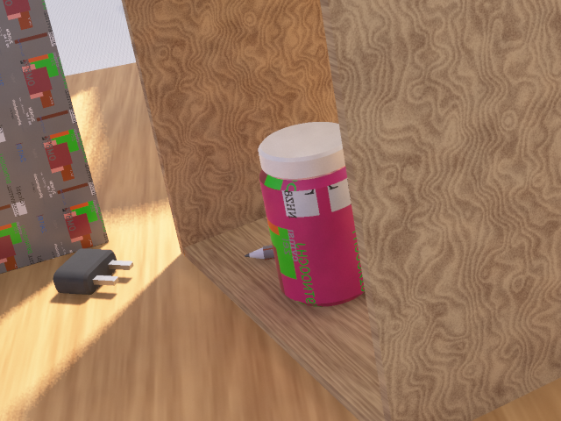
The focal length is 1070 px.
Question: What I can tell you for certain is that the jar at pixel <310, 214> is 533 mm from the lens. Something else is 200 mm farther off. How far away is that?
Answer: 733 mm

